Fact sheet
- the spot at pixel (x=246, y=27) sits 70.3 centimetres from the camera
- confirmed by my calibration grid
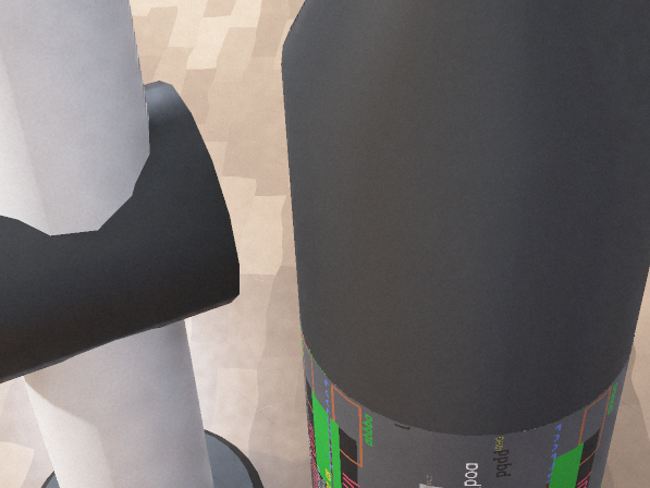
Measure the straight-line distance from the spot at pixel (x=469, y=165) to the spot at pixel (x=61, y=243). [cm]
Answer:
11.2
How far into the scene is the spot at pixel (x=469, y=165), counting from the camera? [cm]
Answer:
20.6
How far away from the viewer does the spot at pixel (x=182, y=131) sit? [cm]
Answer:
28.2
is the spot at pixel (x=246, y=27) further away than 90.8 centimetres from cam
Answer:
No
